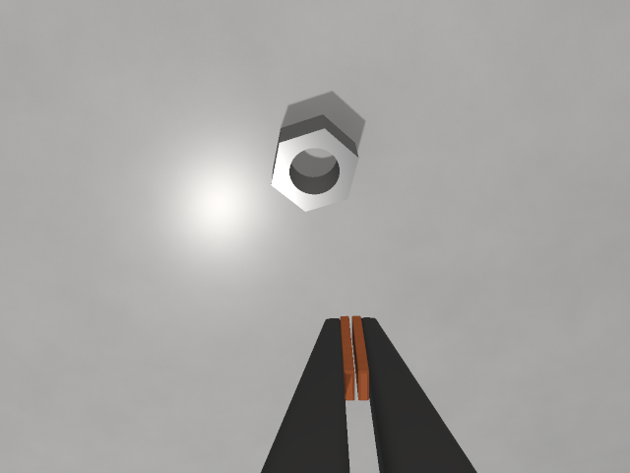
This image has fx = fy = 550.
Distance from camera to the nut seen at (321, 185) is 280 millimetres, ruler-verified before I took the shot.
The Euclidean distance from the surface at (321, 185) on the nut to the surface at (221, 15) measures 92 millimetres.
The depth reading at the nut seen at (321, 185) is 280 millimetres.
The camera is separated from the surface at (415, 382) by 112 millimetres.
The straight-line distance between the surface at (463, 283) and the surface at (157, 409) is 221 millimetres.
